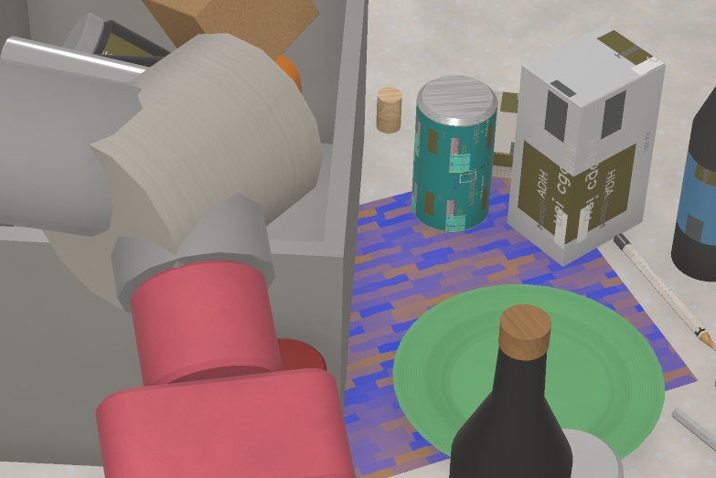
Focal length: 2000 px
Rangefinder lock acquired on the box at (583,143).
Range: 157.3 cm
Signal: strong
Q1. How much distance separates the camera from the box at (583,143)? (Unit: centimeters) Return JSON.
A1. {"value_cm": 157.3}

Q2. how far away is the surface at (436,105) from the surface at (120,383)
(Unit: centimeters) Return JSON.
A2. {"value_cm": 36.8}

